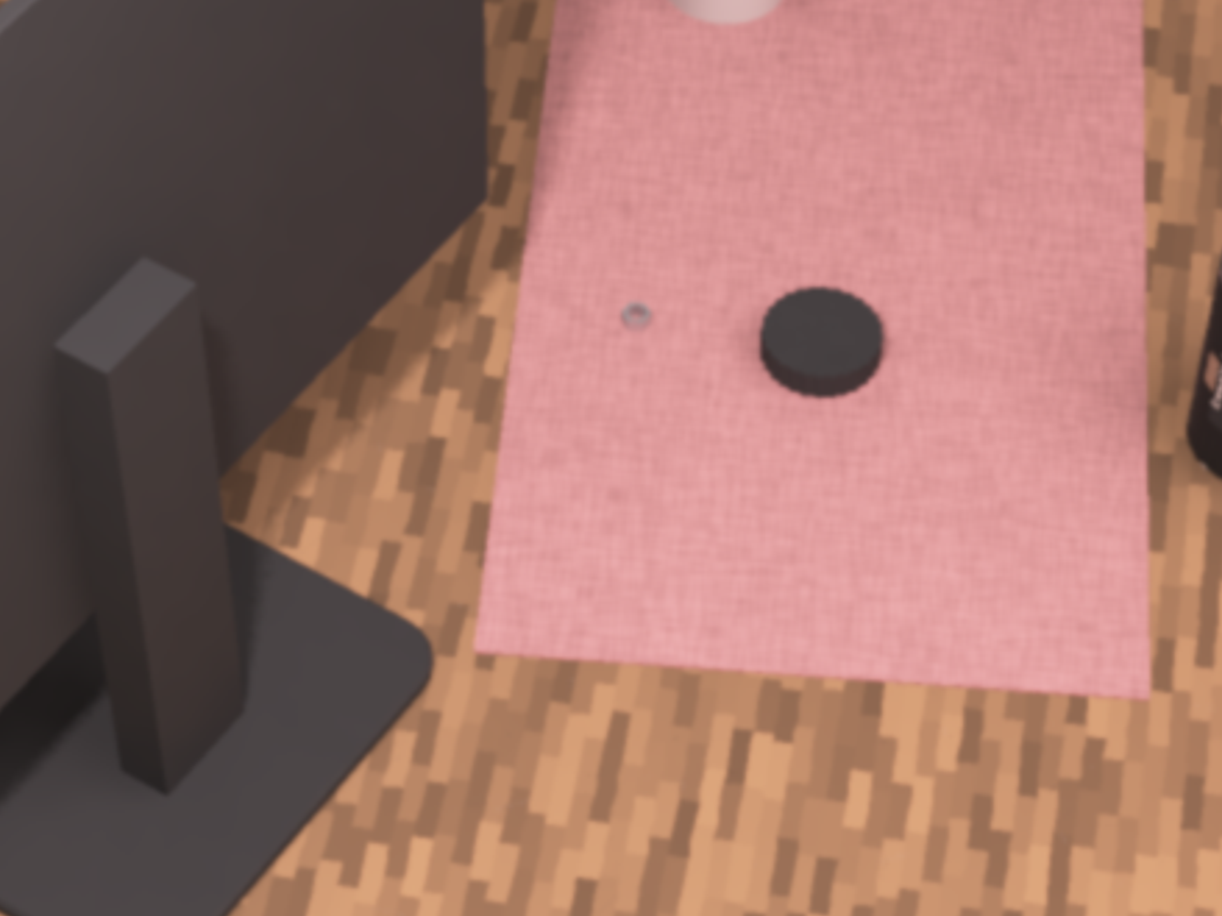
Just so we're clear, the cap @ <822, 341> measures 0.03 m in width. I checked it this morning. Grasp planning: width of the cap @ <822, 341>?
0.03 m
